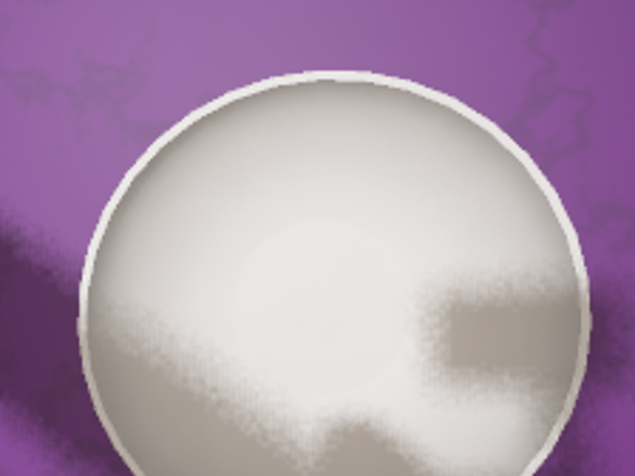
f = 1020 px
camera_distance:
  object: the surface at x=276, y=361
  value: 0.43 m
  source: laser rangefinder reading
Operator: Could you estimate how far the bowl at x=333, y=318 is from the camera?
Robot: 0.429 m.
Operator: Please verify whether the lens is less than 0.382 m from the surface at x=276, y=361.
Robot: No.
